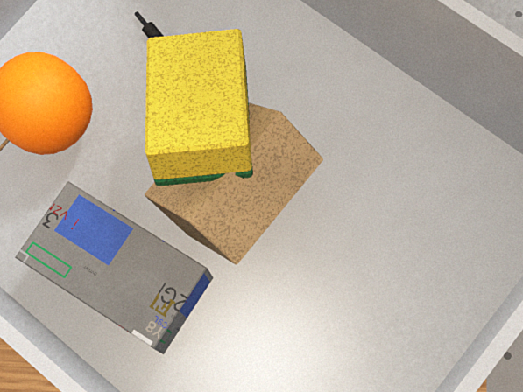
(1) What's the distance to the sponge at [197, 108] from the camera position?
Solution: Roughly 20.7 inches from the viewpoint.
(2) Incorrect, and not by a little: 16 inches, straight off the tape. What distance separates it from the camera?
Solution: No need to estimate: it's 16 inches.
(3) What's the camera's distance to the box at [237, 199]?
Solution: The depth is 16.4 inches.
